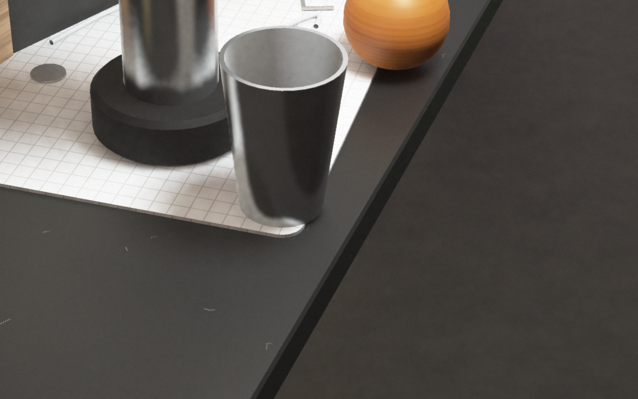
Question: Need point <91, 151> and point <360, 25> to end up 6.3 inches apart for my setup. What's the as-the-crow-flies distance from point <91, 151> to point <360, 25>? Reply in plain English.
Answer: ~8.3 inches

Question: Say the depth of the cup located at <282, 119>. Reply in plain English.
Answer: Somewhere near 33.6 inches.

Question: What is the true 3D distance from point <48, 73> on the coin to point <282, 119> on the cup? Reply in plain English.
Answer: About 10.4 inches.

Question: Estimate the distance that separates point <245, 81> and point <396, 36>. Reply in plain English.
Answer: They're about 8.2 inches apart.

